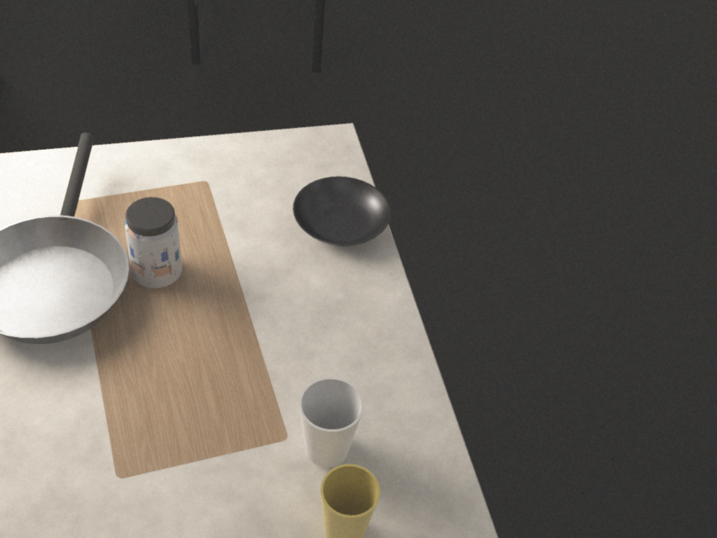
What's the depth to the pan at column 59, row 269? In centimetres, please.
144.4cm
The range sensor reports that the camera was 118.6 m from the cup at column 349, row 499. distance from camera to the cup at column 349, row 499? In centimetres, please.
About 118.6cm, going by the photo. Is 118.6 m a typo?
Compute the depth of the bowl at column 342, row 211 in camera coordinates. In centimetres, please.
157.8cm
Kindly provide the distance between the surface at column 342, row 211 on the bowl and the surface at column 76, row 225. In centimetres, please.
42.5cm
